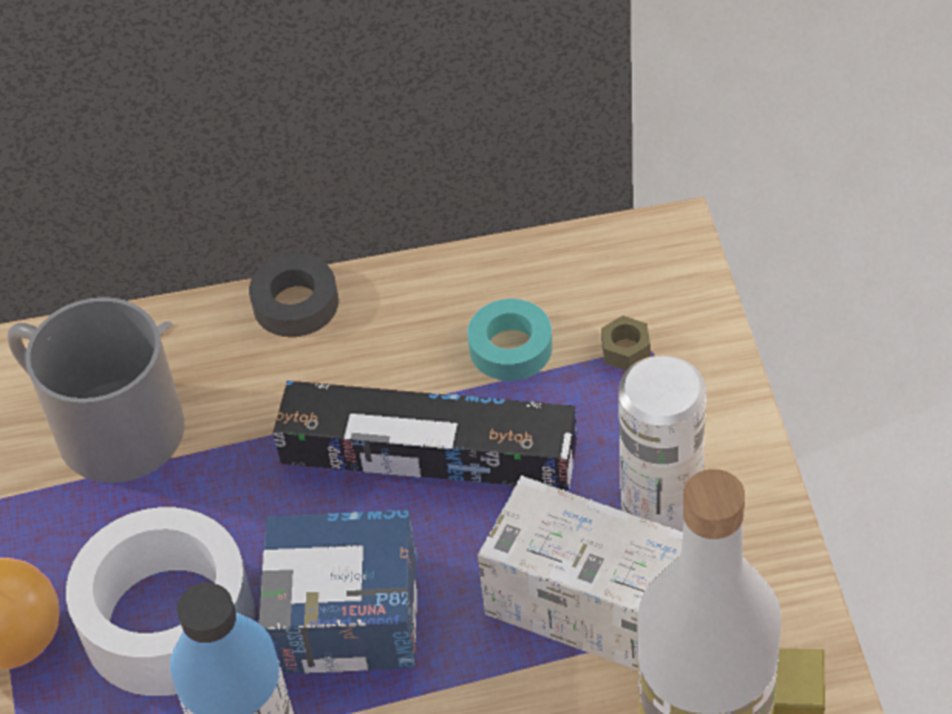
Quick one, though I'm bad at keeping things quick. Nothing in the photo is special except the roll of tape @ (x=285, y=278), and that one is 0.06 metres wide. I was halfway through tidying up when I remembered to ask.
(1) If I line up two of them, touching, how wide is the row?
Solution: 0.12 metres.
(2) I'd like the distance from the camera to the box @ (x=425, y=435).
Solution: About 1.32 metres.
